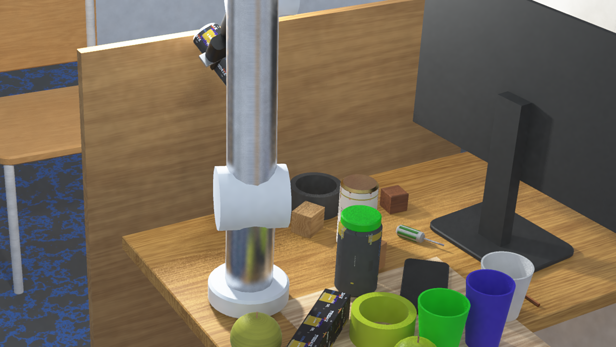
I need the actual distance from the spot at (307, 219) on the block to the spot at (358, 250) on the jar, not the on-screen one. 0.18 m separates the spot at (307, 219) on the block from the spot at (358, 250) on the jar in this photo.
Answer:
0.18 m
